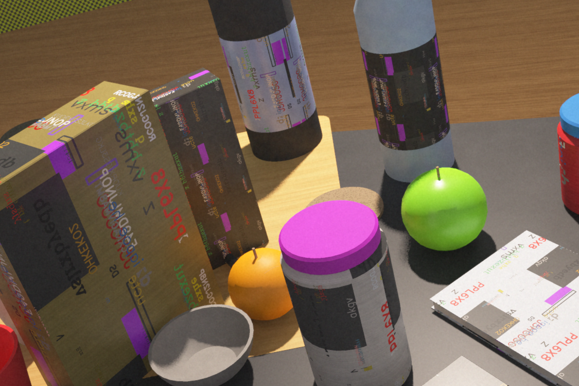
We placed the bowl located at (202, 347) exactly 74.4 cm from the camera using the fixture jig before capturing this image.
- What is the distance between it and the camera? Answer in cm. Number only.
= 74.4
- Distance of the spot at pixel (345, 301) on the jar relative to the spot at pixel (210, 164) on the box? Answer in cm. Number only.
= 25.6
